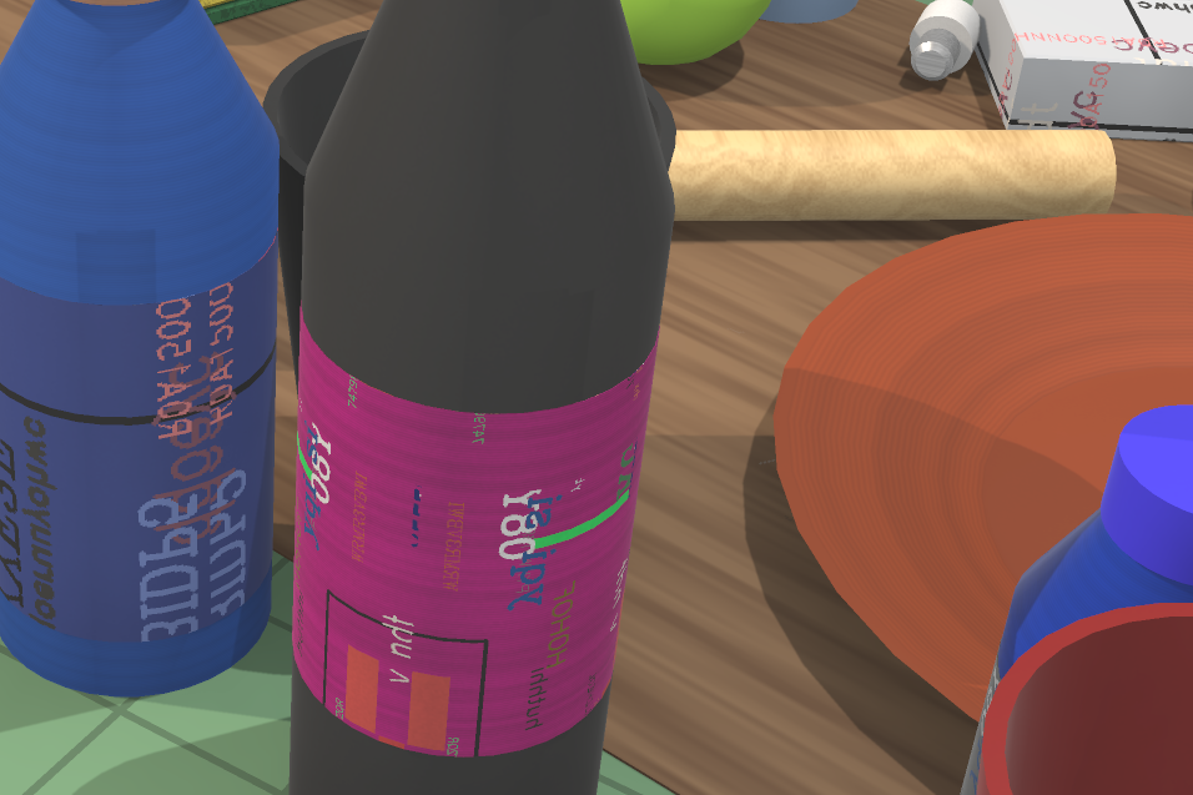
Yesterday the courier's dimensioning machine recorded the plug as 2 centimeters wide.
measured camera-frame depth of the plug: 74 centimeters.
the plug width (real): 2 centimeters.
